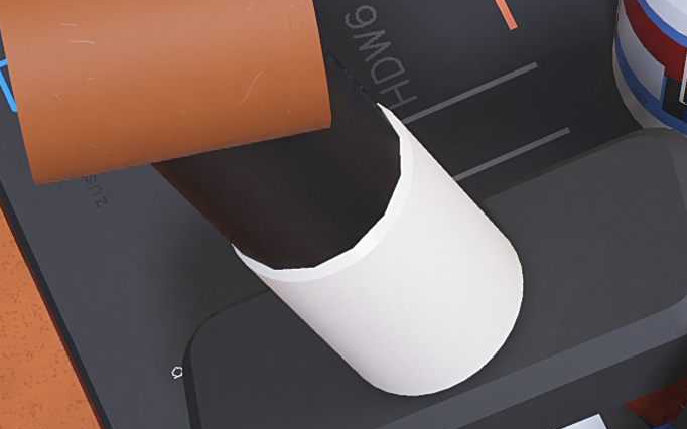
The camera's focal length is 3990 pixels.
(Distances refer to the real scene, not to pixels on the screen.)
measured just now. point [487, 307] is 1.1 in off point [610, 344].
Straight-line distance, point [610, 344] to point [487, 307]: 1.1 in.
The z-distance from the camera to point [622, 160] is 34.6 in.
